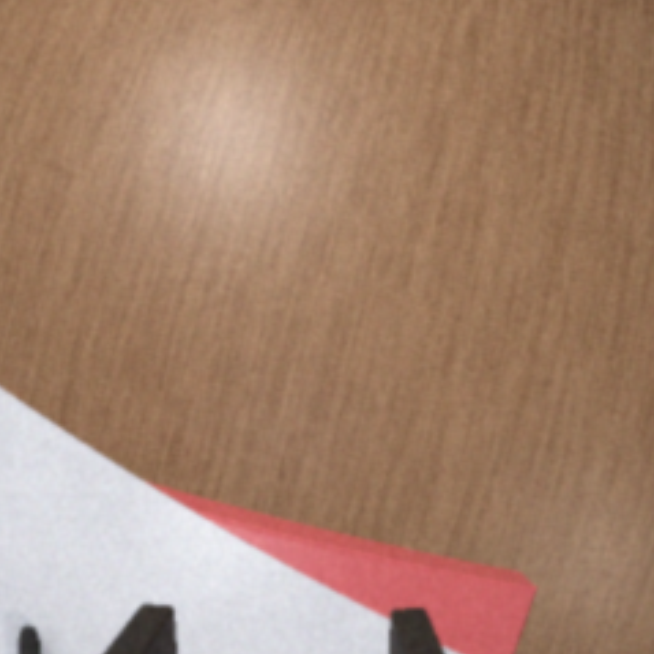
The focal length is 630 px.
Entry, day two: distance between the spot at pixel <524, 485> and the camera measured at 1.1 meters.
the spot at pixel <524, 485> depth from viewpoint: 1.1 meters
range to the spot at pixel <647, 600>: 1.085 meters
